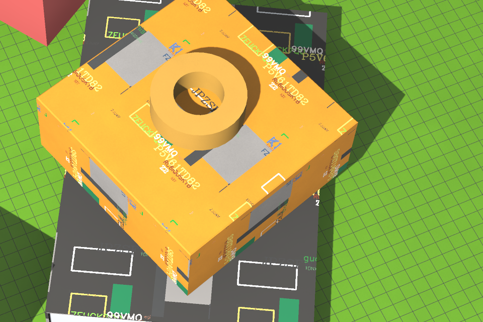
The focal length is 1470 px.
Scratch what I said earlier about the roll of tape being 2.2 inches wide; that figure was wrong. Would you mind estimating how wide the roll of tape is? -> 2.4 inches.
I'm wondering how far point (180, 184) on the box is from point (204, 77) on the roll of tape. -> 2.9 inches.
